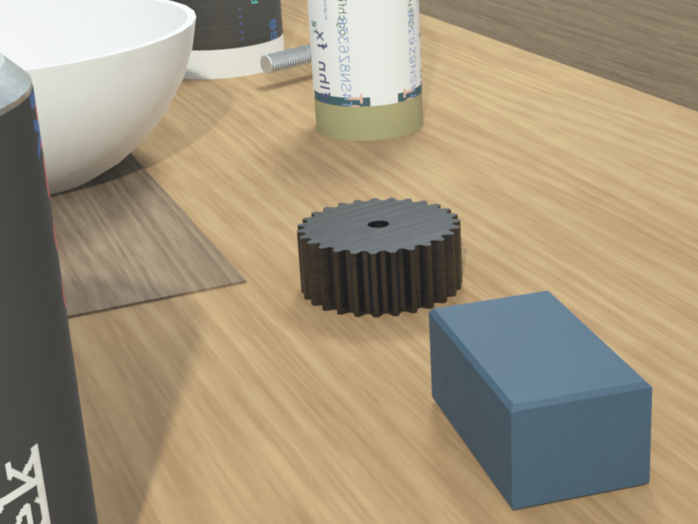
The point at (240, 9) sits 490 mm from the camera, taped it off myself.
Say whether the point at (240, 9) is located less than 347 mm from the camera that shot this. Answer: no
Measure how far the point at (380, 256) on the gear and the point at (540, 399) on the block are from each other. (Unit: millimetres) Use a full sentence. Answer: The segment joining the point at (380, 256) on the gear and the point at (540, 399) on the block has a length of 82 mm.
